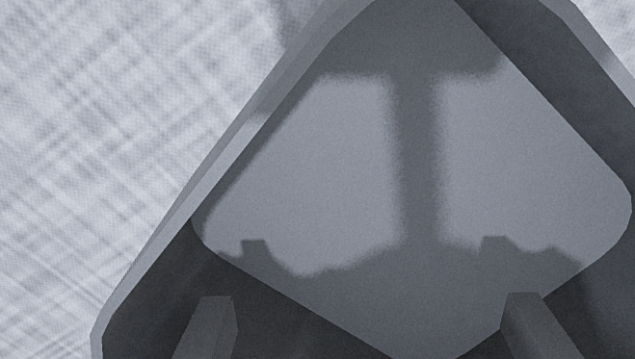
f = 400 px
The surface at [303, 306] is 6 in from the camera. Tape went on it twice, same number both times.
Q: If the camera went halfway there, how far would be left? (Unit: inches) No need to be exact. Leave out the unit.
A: 3
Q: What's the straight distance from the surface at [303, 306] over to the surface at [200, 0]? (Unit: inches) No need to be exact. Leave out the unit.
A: 4
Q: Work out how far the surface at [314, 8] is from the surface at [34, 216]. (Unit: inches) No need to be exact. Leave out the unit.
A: 5
